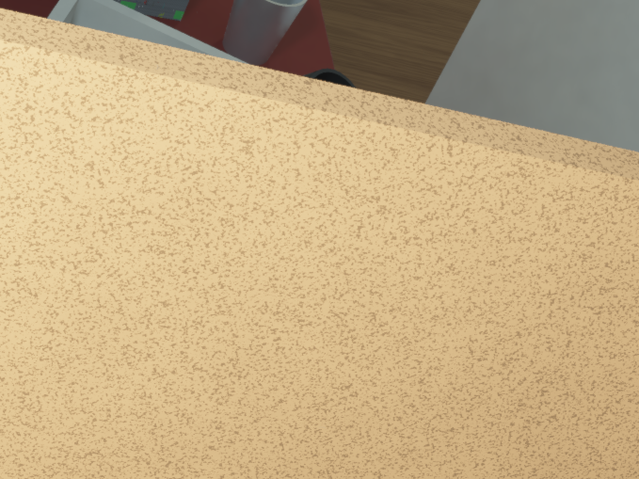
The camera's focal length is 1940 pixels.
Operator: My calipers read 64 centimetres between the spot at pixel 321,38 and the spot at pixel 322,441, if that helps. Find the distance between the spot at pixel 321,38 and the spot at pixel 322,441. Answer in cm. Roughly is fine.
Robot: 64 centimetres, going by the figure you gave.
